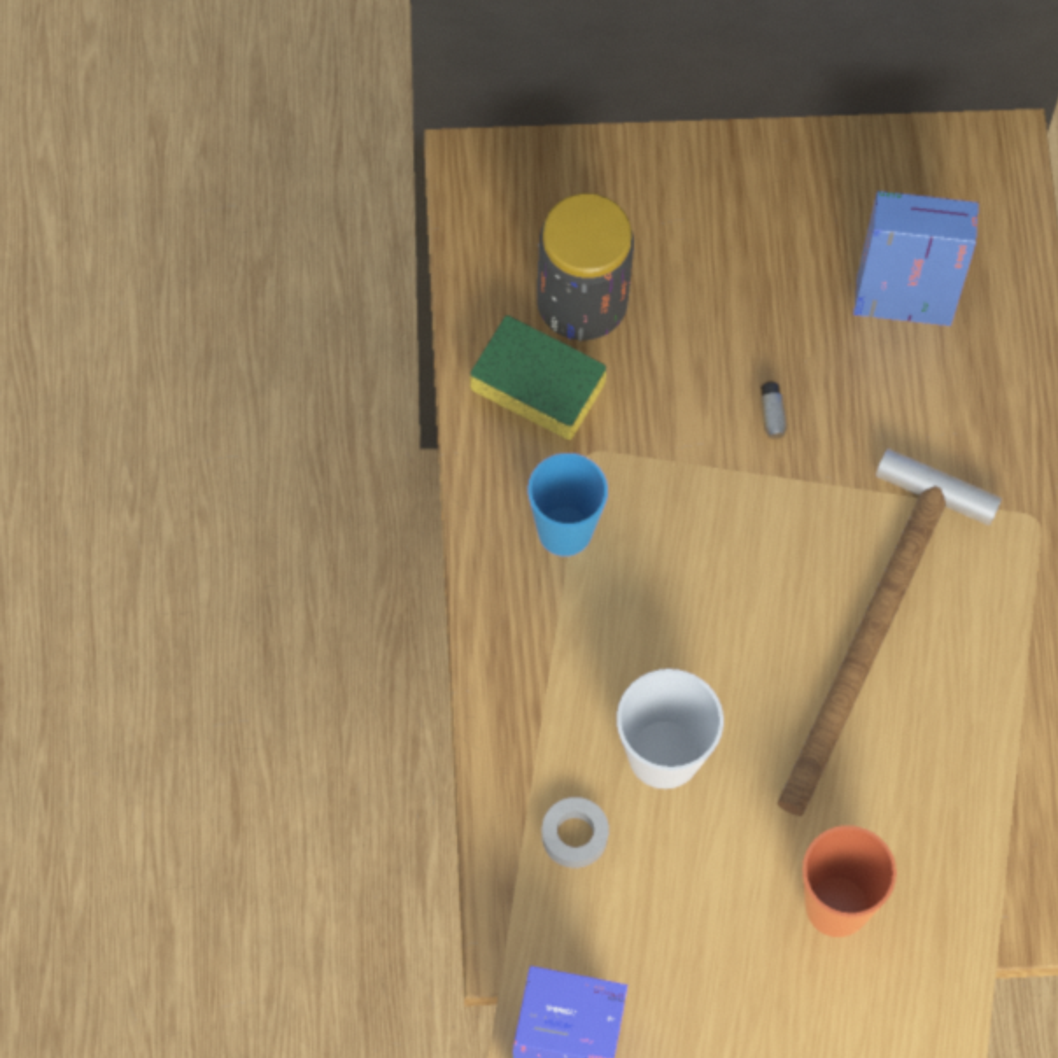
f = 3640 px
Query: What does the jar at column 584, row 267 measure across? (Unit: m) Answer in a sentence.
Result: The jar at column 584, row 267 measures 0.08 m across.
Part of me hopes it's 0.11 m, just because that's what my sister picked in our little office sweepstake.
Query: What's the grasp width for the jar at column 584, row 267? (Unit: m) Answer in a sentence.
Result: The width of the jar at column 584, row 267 is 0.08 m.
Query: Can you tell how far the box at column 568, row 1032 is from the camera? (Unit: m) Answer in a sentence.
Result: The distance from the camera to the box at column 568, row 1032 is 2.9 m.
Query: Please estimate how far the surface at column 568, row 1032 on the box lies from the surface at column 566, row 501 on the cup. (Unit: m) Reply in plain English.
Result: Straight-line distance, the surface at column 568, row 1032 on the box to the surface at column 566, row 501 on the cup: 0.51 m.
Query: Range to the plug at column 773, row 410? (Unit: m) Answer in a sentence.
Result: The plug at column 773, row 410 is at a depth of 3.23 m.
